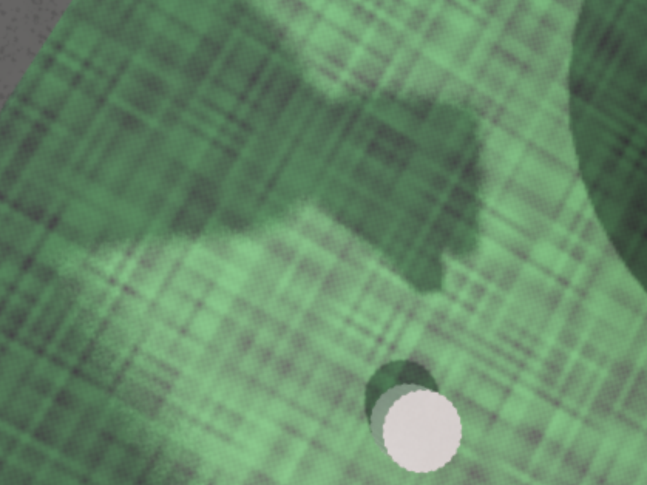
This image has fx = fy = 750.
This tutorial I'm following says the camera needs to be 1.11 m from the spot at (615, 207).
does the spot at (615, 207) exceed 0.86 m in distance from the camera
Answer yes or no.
no
